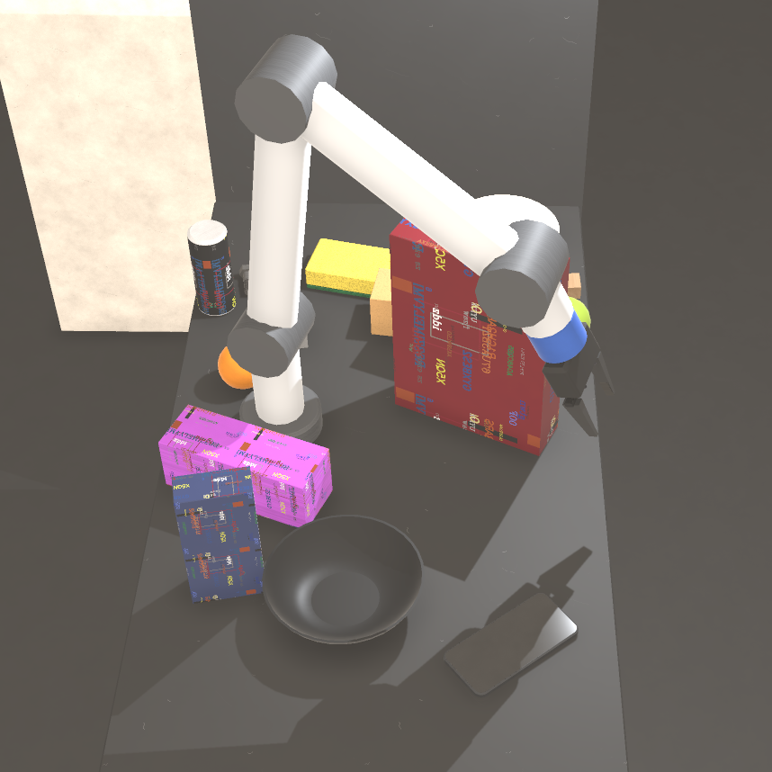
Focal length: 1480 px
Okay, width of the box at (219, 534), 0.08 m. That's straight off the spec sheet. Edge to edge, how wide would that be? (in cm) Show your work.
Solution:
Real size = 8.0 cm (your figure)
So the width is 8.0 cm.
